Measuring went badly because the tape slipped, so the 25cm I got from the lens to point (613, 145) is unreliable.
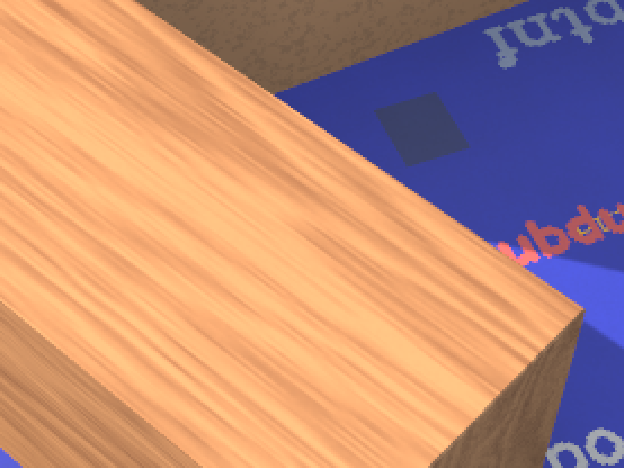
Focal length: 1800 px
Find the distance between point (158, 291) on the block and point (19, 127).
4cm
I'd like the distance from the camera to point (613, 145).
35cm
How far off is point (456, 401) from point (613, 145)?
11cm
